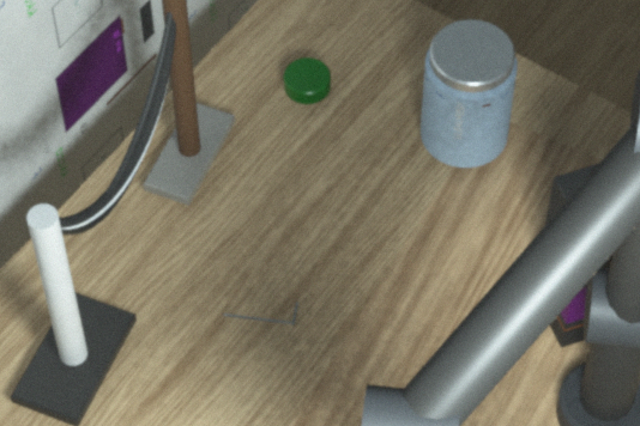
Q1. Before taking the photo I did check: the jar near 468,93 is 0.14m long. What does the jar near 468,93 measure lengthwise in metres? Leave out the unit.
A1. 0.14

